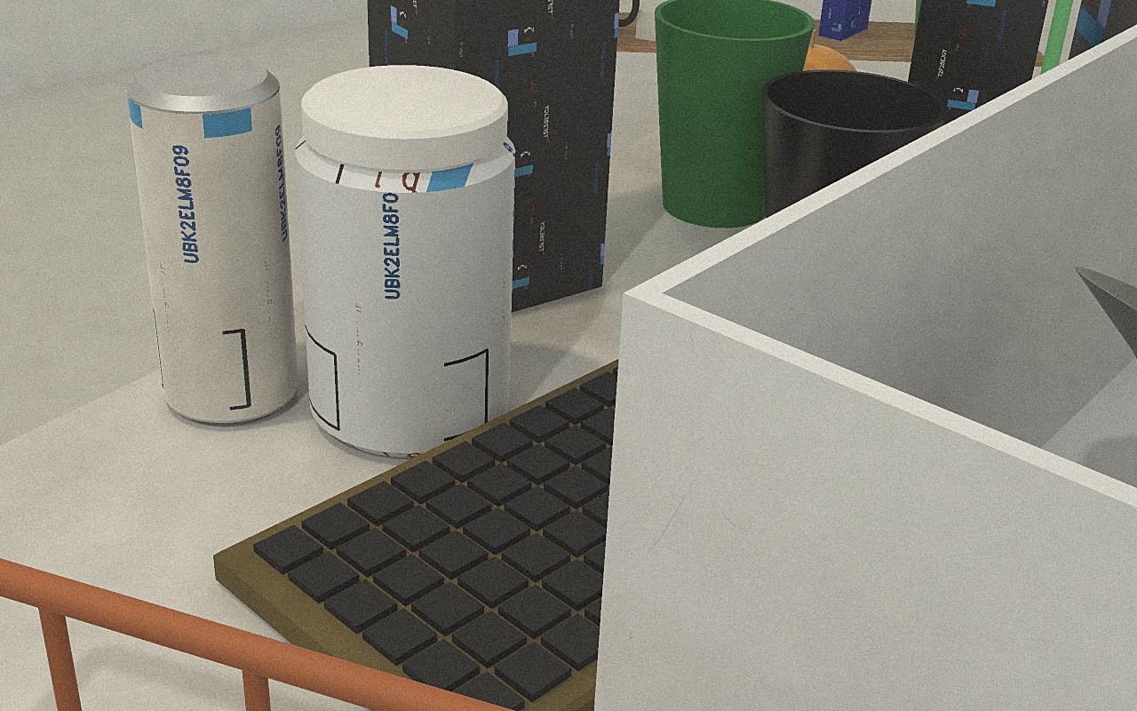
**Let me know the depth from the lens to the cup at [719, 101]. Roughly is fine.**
68 centimeters

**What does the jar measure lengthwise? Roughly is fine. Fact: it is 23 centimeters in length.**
23 centimeters

